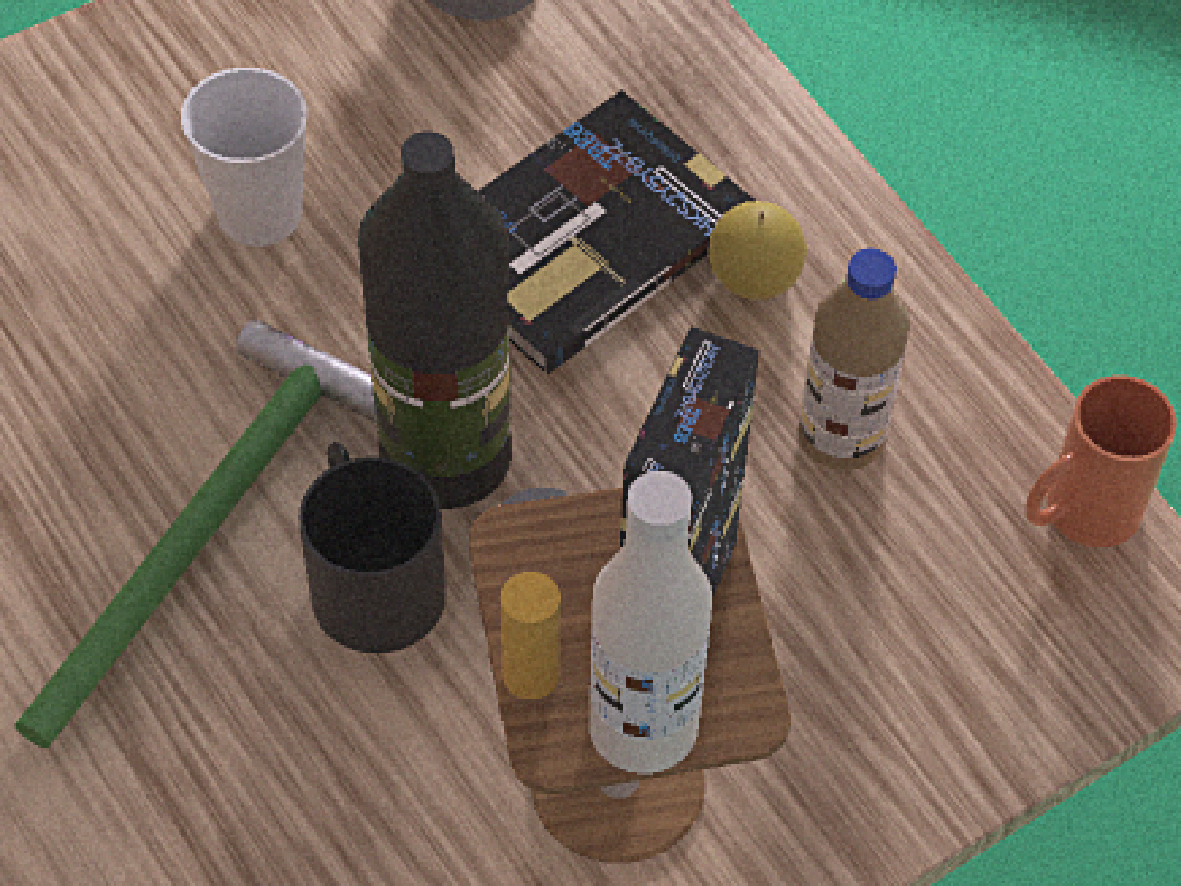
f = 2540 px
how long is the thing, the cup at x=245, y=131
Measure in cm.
Along its longest axis, the cup at x=245, y=131 measures 12 cm.
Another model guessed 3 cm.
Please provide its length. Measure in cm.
The span of the cup at x=245, y=131 along its longest direction is 12 cm.
